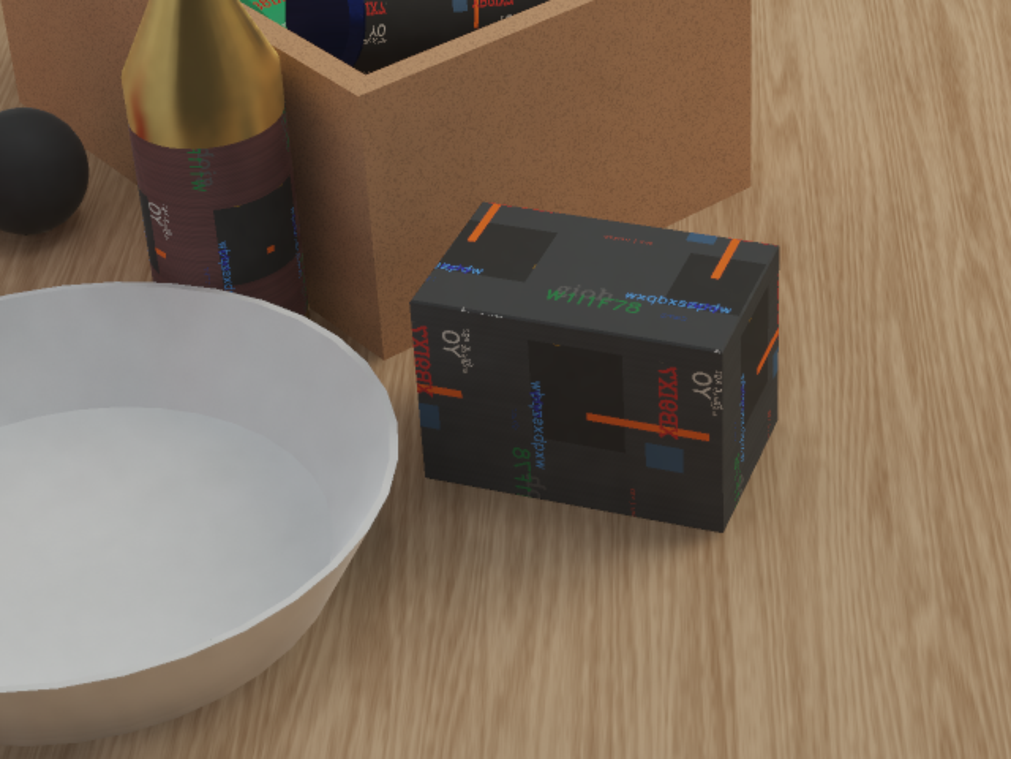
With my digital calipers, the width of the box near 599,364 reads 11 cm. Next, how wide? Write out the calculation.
True size = 11.0 cm (your figure)
So the width is 11.0 cm.
